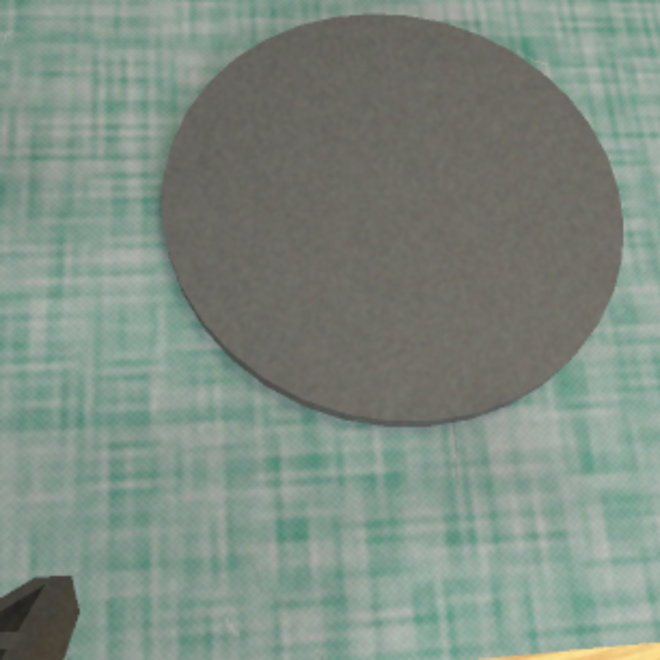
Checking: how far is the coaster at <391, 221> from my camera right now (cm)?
19
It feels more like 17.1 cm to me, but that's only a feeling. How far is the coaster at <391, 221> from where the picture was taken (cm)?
19
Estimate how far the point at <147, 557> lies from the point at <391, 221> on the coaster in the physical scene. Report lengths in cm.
8.3
